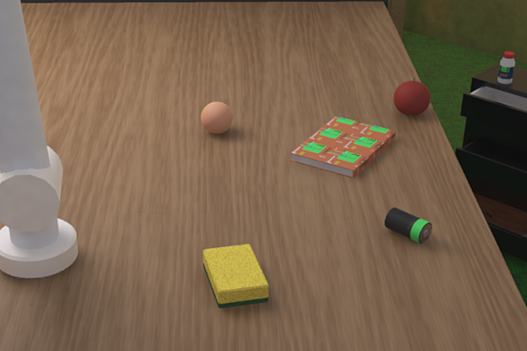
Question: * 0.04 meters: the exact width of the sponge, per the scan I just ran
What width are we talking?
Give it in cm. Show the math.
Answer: Real size = 4.0 cm (as stated)
Answer: 4.0 cm
